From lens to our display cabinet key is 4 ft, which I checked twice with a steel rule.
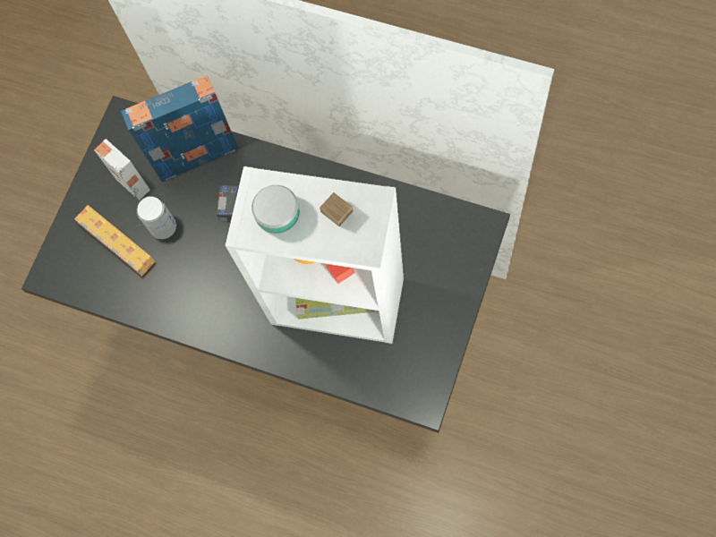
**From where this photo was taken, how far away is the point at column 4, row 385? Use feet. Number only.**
10.8

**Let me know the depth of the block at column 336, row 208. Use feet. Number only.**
5.9

